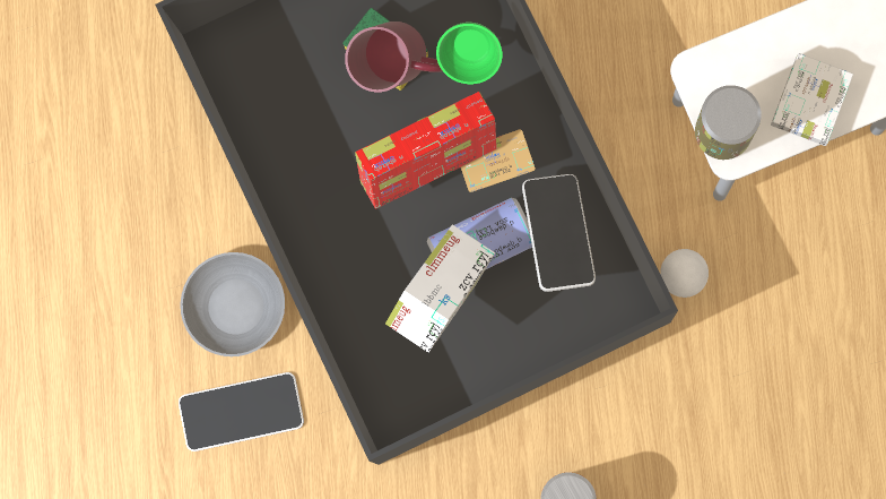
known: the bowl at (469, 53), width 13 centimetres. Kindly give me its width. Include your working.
Actual size ~ 13.0 cm (given)
There's nothing to calculate: the width is 13.0 cm.
